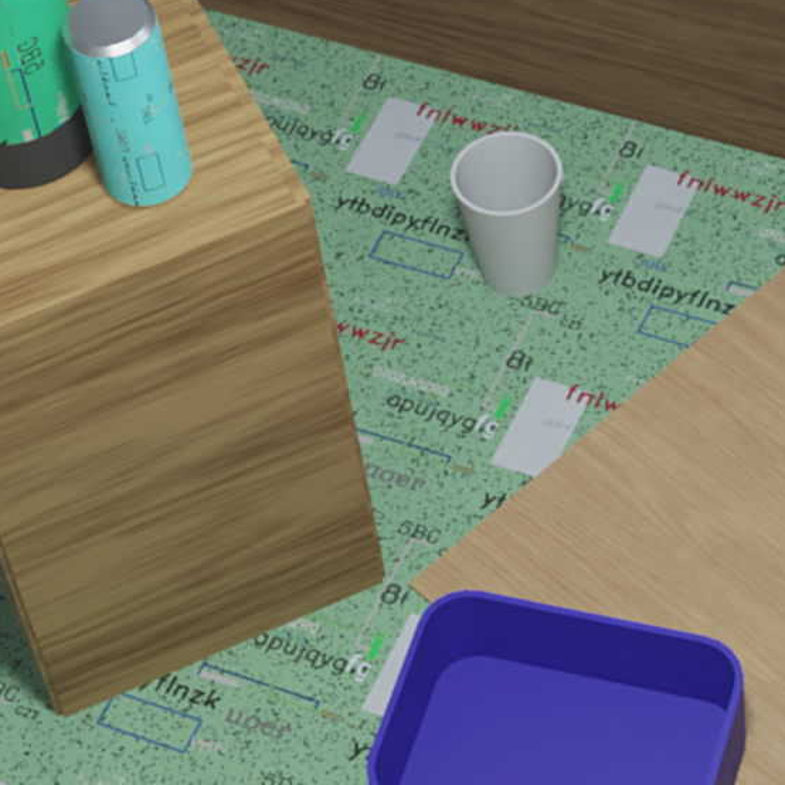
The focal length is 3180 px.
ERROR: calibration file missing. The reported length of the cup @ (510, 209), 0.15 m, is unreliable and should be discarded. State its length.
0.12 m.

